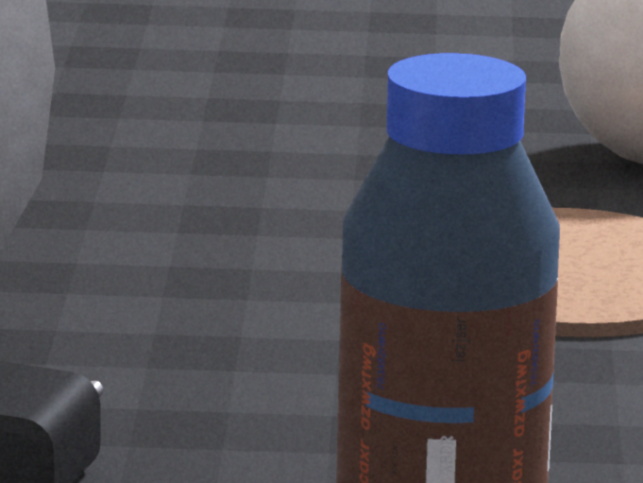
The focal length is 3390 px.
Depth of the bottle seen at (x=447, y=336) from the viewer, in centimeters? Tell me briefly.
It's roughly 73.2 centimeters from the lens.
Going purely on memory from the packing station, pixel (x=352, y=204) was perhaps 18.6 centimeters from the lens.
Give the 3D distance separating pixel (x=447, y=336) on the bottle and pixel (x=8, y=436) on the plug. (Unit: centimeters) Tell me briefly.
About 11.1 centimeters.
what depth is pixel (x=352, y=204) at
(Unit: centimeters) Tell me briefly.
Roughly 74.6 centimeters.
